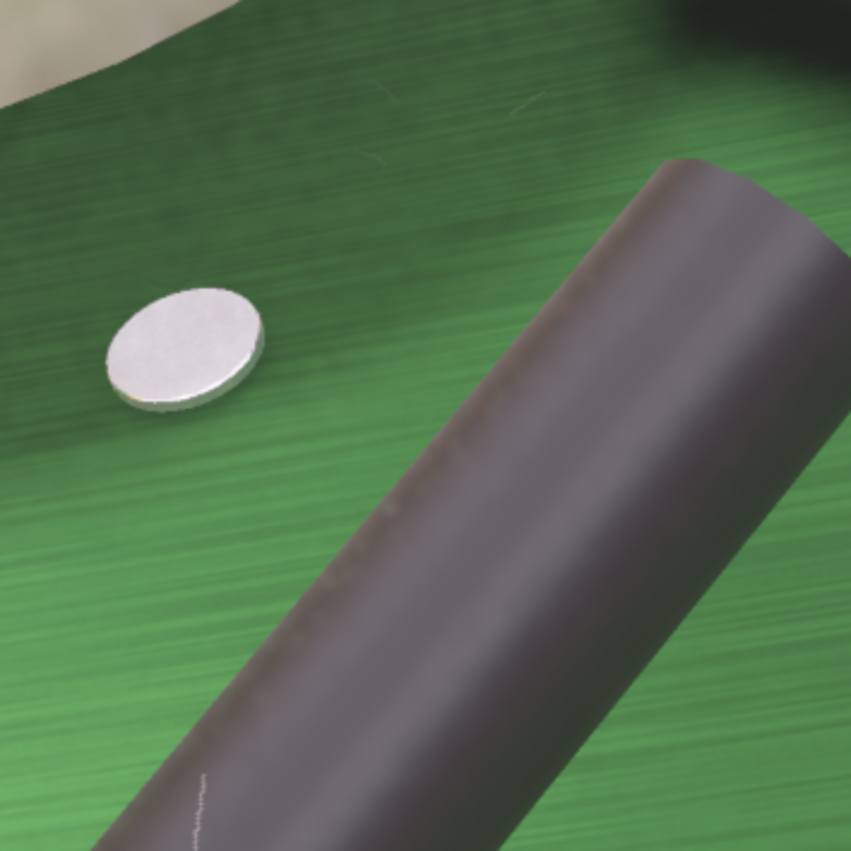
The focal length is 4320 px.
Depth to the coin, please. 50.2 centimeters
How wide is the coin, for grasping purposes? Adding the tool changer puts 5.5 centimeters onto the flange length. 1.8 centimeters
